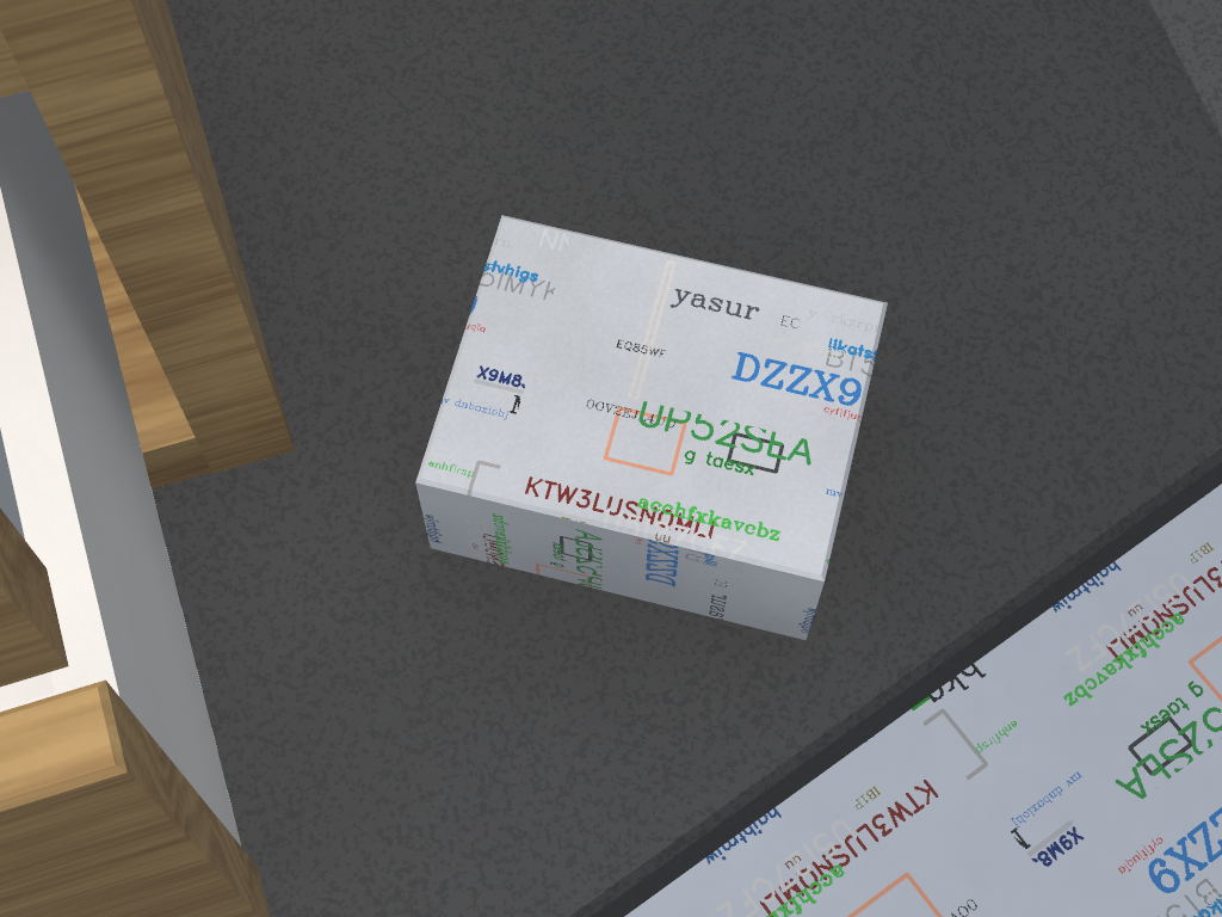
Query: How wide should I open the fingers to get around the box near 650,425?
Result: Approximately 7.5 cm.
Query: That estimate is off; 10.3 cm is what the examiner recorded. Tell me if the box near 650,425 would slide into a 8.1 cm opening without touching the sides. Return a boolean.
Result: False
